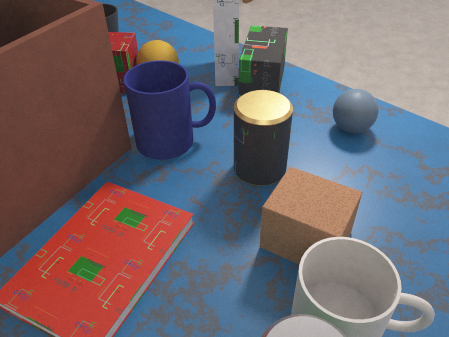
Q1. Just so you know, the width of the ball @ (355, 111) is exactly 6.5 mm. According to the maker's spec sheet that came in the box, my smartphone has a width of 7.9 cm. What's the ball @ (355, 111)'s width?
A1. About 6.5 cm, going by the photo. Is 6.5 mm a typo?

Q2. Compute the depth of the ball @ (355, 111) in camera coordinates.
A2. About 63.7 cm.

